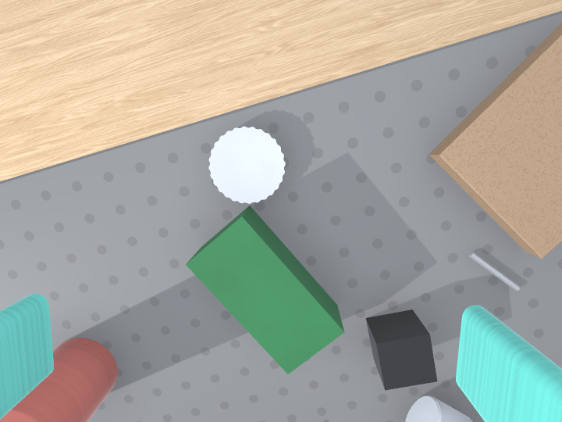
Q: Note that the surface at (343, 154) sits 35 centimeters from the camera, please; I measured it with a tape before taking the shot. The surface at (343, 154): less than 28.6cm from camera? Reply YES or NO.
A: NO
